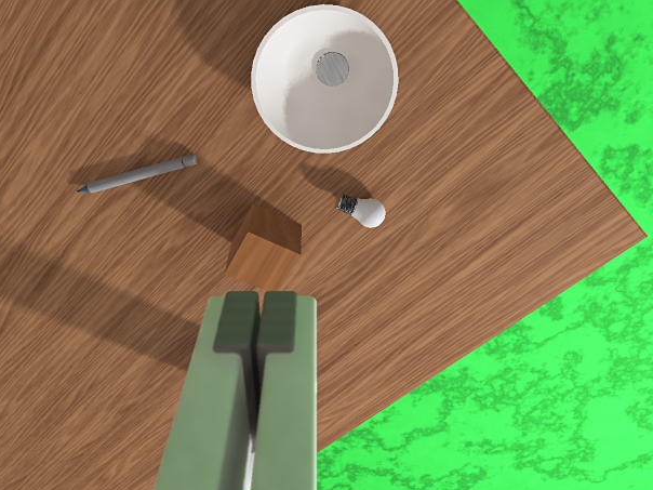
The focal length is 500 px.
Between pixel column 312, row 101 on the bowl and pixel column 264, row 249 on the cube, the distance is 4 inches.
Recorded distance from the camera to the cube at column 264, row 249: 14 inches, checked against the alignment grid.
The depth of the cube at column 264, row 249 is 14 inches.
